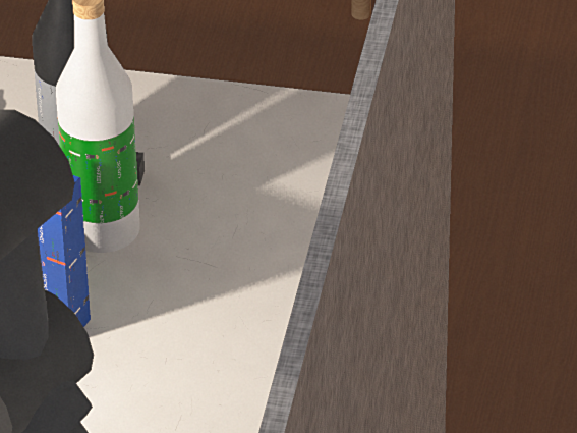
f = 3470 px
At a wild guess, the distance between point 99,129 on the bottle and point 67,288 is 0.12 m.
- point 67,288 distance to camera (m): 3.39
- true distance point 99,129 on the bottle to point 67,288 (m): 0.16
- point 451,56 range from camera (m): 3.65
